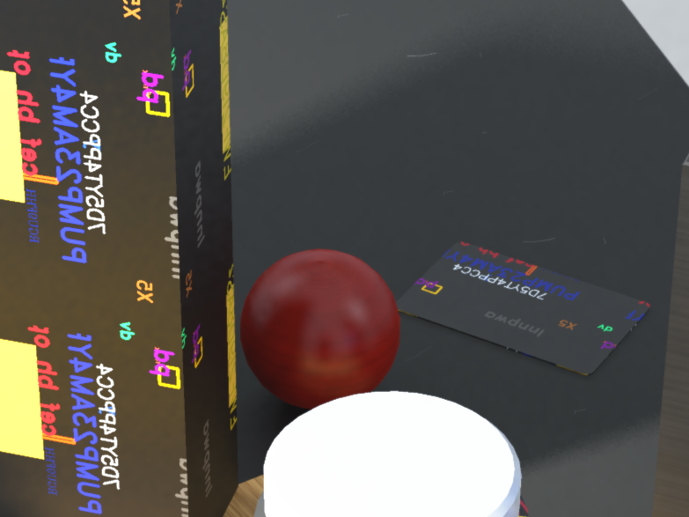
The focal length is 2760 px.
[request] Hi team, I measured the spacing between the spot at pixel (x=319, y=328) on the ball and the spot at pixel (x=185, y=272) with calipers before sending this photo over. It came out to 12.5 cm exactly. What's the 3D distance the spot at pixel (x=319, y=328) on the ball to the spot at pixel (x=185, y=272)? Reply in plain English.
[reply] It's 12.5 cm.
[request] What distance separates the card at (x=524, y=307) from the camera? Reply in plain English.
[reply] That's 114 cm.
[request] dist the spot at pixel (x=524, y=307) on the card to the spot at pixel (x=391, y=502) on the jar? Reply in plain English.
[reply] I get 34.7 cm.
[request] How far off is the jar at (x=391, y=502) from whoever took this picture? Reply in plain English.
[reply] Depth: 80.1 cm.
